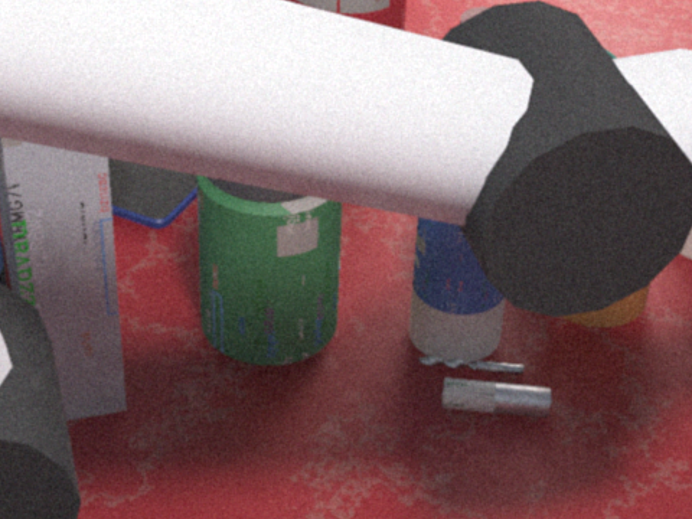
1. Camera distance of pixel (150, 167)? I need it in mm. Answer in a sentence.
The camera is separated from pixel (150, 167) by 1136 millimeters.
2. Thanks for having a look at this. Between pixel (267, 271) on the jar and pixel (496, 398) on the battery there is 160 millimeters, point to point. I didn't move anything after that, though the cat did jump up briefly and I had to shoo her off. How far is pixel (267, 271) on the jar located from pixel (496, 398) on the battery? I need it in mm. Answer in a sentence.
The distance from pixel (267, 271) on the jar to pixel (496, 398) on the battery is 160 millimeters.
